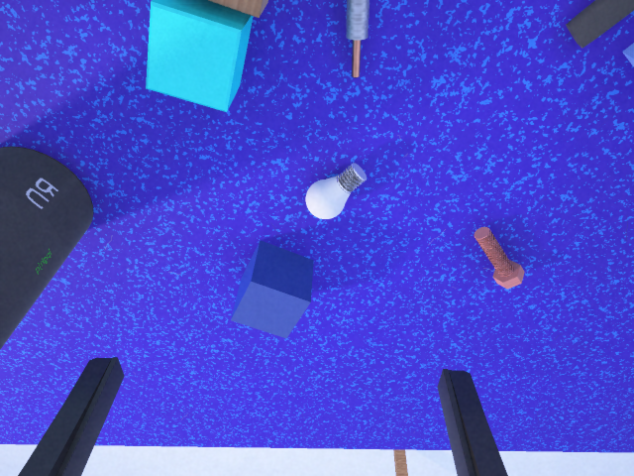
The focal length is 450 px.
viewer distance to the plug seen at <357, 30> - 8 in
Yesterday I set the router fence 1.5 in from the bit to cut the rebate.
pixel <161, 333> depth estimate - 14 in
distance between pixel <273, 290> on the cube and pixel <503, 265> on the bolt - 6 in
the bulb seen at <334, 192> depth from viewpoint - 9 in
